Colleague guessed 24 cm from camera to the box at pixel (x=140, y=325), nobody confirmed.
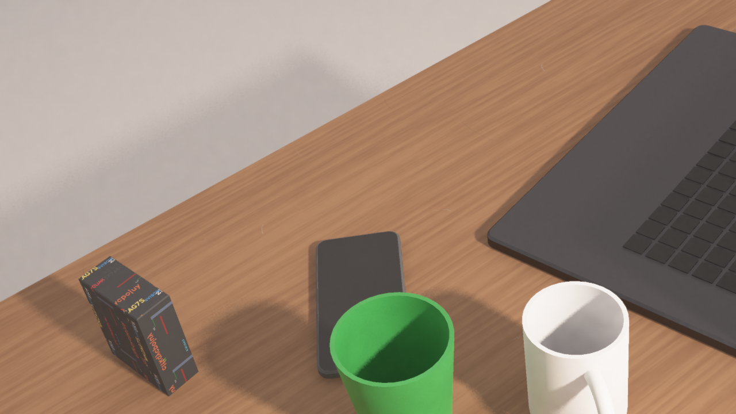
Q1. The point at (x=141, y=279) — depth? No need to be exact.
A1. 76 cm

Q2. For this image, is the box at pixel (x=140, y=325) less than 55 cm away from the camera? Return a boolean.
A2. false

